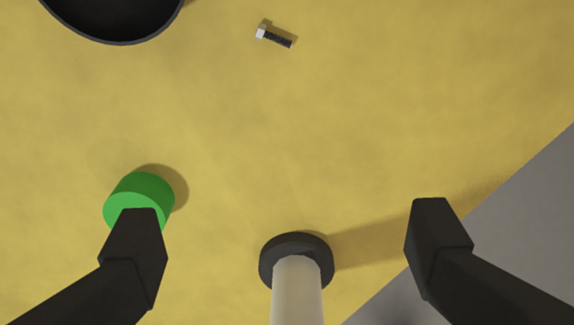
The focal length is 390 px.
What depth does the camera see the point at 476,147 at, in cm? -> 38.4
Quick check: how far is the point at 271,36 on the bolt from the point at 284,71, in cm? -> 3.6
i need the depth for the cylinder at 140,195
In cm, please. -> 37.4
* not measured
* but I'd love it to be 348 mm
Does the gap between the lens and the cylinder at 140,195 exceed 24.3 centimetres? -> Yep
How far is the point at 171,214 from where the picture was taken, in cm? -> 43.4
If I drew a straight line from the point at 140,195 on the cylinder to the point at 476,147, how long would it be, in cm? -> 33.5
